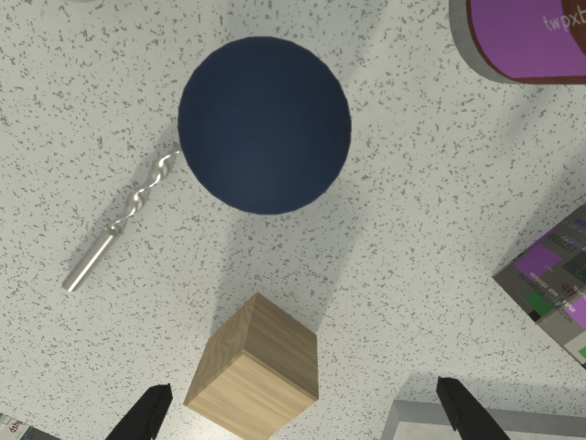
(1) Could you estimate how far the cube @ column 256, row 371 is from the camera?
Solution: Around 13.6 centimetres
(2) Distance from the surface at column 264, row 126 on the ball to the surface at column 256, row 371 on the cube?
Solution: Around 10.1 centimetres
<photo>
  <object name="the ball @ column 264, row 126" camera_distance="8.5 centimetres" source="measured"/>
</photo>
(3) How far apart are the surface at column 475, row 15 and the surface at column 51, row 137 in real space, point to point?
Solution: Around 17 centimetres
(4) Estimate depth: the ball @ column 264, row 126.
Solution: 8.5 centimetres
